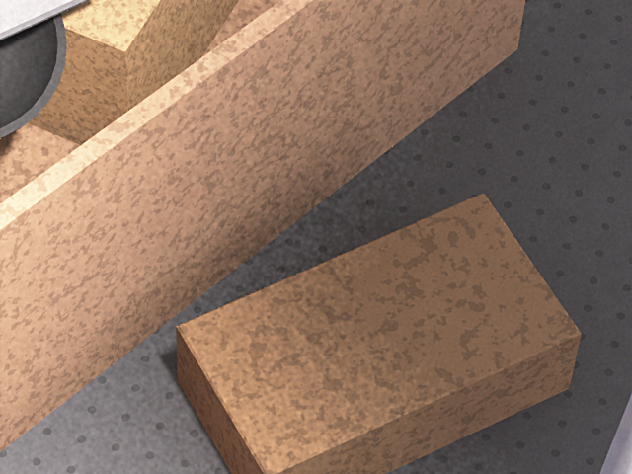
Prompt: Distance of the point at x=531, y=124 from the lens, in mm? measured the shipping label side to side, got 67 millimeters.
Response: 906

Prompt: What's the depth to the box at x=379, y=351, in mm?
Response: 807

